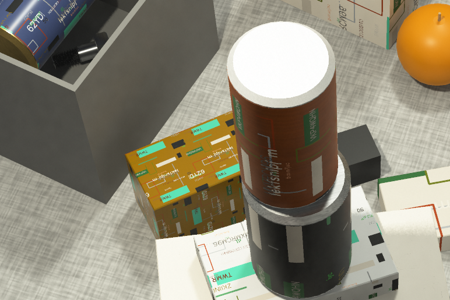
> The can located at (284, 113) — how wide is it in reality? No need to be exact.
It measures about 6 centimetres.
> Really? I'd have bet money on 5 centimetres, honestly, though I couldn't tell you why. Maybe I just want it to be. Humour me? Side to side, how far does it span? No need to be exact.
Looks like 6 centimetres.
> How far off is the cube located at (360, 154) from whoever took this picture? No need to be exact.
About 131 centimetres.
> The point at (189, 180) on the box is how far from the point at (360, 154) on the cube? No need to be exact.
16 centimetres or so.
